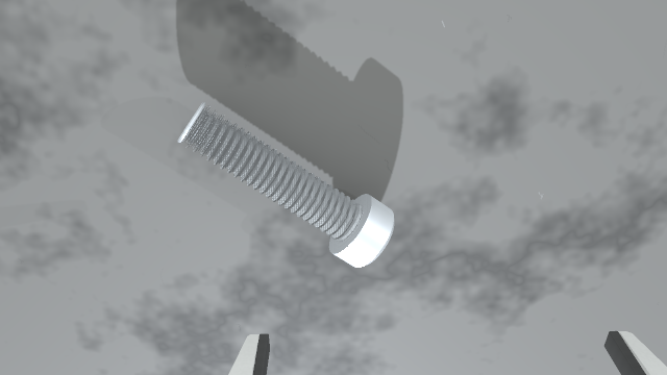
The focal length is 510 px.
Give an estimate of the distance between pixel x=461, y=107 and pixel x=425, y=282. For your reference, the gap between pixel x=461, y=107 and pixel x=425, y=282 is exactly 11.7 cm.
The answer is 11.7 cm.

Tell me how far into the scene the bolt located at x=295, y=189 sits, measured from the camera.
26 cm from the camera.

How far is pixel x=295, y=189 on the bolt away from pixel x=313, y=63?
Straight line: 6.5 cm.

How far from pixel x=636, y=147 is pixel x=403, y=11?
I get 15.4 cm.

